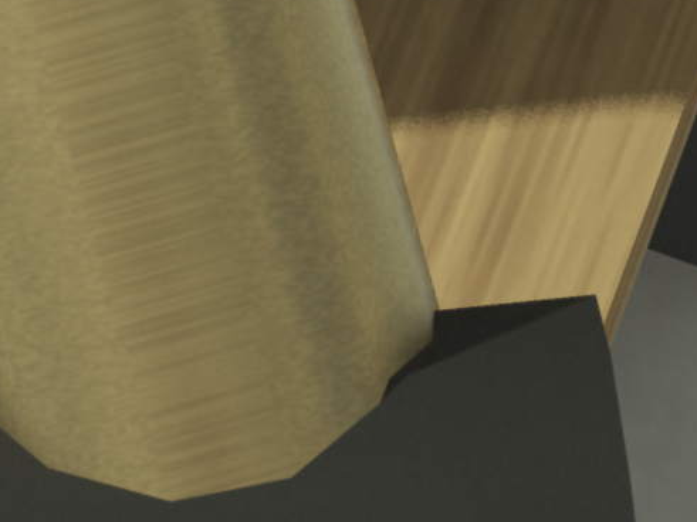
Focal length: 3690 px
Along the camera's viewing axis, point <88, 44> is 53 centimetres out.
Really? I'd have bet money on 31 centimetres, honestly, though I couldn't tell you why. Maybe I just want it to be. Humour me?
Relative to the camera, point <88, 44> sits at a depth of 53 centimetres.
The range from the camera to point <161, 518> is 53 centimetres.
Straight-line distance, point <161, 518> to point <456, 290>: 32 centimetres.
